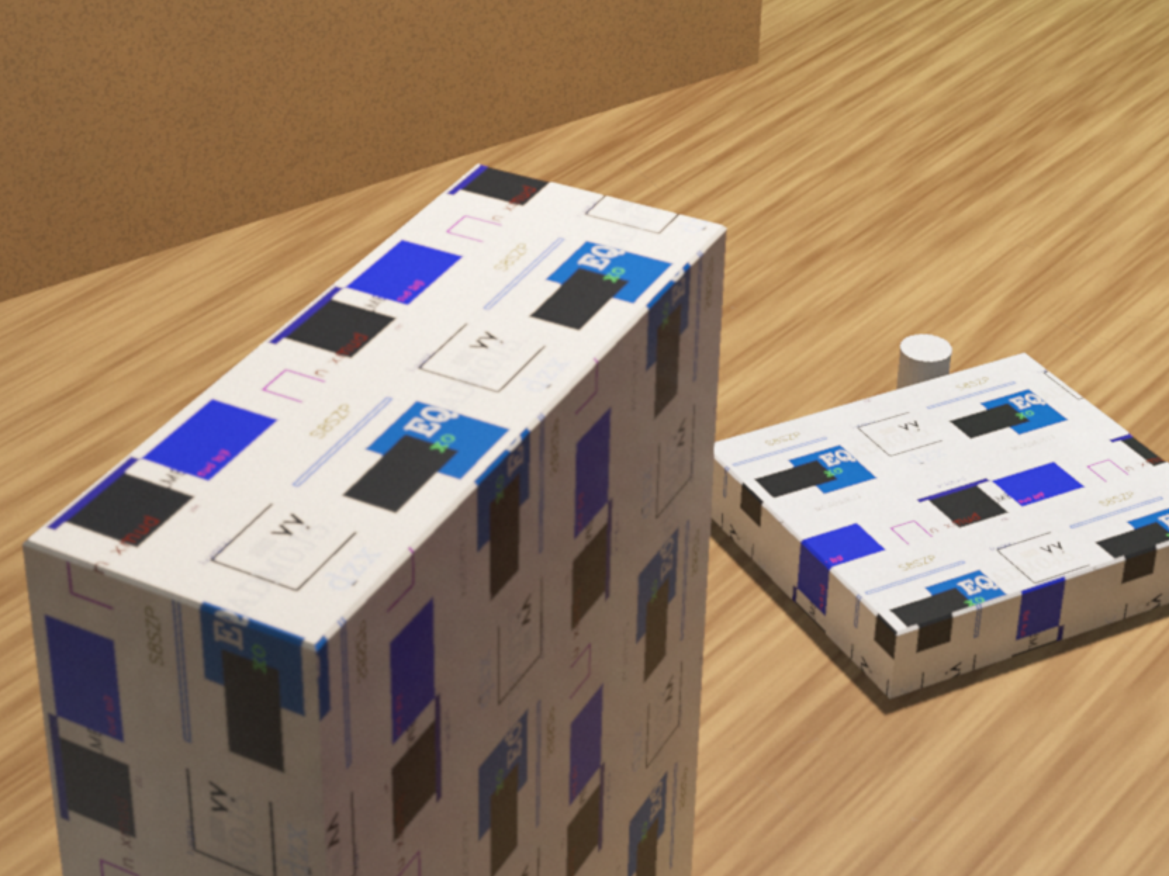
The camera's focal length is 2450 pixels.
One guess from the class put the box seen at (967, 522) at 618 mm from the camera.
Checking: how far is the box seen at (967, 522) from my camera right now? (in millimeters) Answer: About 716 mm
